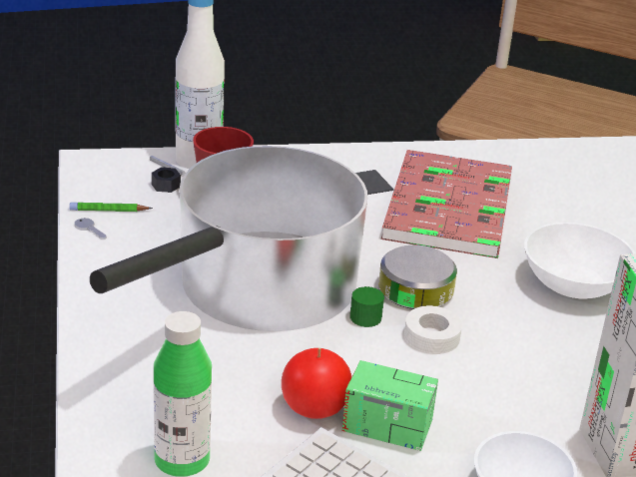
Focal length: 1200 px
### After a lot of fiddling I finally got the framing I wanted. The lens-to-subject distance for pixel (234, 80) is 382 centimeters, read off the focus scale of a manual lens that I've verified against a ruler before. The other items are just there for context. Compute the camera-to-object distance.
382 centimeters.

